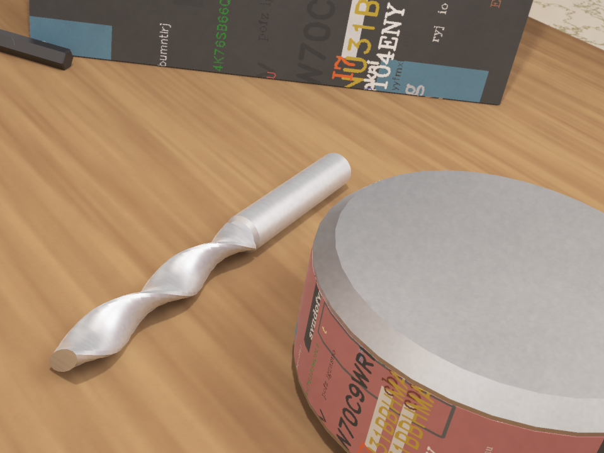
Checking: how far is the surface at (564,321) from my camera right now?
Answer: The depth is 16.1 centimeters.
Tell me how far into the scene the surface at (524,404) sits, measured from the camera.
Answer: I'd say 14.2 centimeters.
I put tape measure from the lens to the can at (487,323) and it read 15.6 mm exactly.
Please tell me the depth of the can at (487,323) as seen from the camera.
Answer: Roughly 15.6 centimeters. The 15.6 mm figure must have the wrong number or unit.
